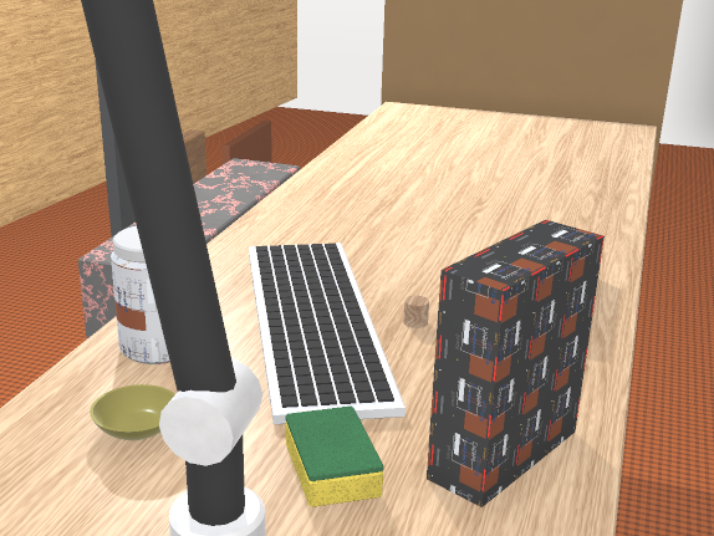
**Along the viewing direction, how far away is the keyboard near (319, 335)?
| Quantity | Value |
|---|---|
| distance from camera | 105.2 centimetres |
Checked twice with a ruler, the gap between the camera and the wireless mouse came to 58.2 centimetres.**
It's 105.2 centimetres away.

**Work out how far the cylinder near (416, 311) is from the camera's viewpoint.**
The depth is 110.4 centimetres.

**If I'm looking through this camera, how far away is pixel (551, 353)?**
The depth is 81.9 centimetres.

